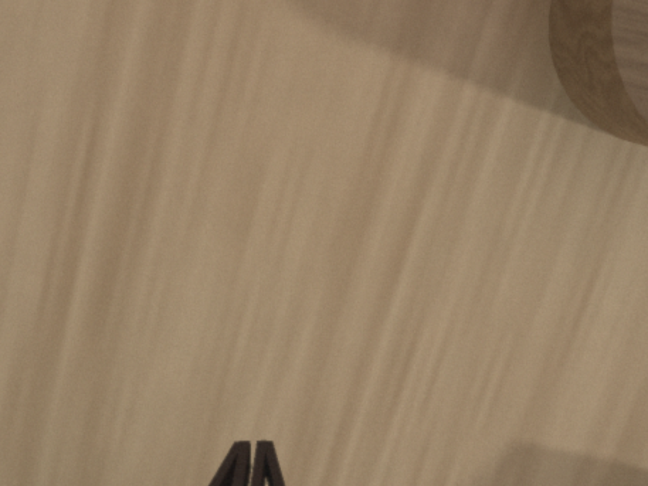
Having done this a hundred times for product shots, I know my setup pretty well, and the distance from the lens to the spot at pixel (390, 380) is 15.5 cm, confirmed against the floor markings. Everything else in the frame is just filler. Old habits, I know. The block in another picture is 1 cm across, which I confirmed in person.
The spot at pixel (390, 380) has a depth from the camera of 15.5 cm.
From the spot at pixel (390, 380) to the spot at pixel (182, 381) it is 4.9 cm.
